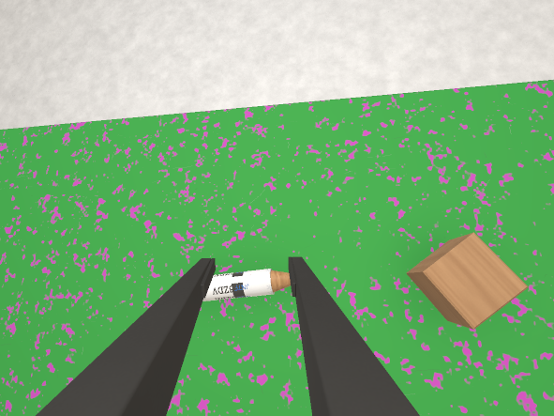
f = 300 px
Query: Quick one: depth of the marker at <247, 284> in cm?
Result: Maybe 21.4 cm.
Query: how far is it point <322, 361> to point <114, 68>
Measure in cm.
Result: I get 163.5 cm.
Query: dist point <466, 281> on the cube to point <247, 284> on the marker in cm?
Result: approx 13.8 cm
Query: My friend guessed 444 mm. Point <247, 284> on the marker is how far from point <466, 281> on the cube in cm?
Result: Straight line: 13.8 cm.
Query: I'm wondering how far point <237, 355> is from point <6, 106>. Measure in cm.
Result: I'd say 184.4 cm.
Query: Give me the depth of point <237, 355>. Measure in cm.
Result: The camera is 22.2 cm from point <237, 355>.
